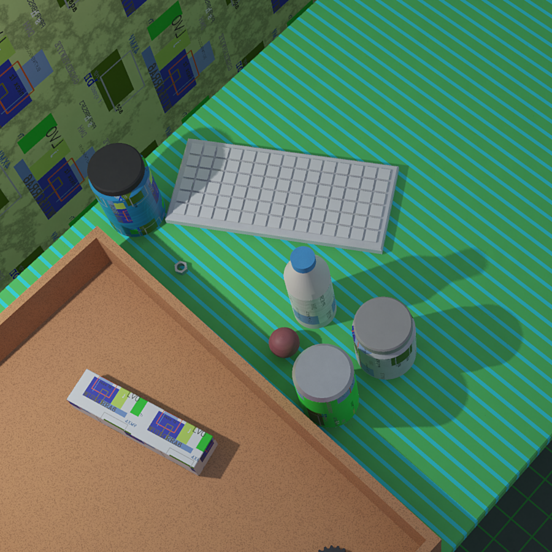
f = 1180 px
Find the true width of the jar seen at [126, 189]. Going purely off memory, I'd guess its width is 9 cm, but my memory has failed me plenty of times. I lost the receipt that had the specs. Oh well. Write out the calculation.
Depth ≈ 152.7 cm
Edge pixels: (99, 203), (153, 176)
Apparent size = √((153 - 99)² + (203 - 176)²) = 60 px
True size = depth × apparent size / focal length = 152.7 × 60 / 1180 = 7.8 cm
